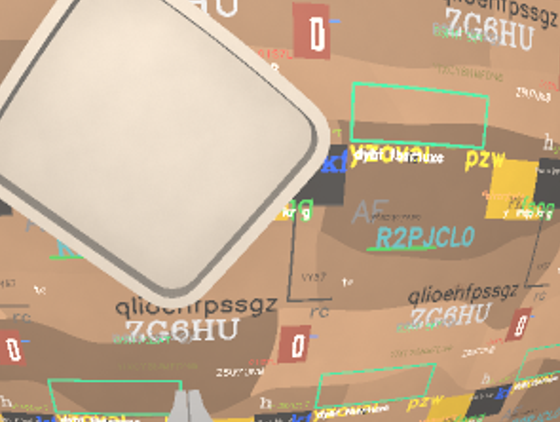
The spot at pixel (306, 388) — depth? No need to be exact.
0.29m
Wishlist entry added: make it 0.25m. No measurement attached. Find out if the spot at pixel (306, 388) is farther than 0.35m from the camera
no
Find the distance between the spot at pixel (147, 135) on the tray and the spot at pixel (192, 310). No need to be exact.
0.1m
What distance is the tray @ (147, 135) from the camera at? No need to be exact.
0.22m
